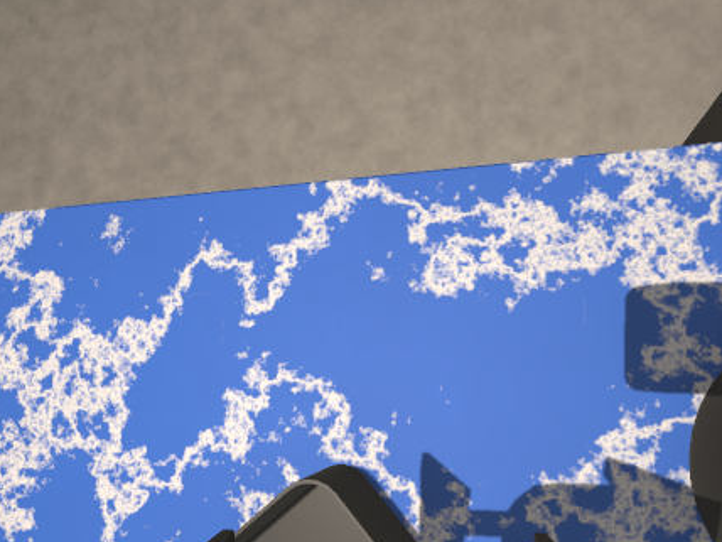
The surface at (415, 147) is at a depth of 128 centimeters.
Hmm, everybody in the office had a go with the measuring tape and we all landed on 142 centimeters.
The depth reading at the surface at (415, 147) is 142 centimeters.
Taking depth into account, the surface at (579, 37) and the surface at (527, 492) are 134 centimeters apart.
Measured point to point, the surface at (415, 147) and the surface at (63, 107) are 106 centimeters apart.
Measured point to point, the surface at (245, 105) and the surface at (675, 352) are 143 centimeters apart.
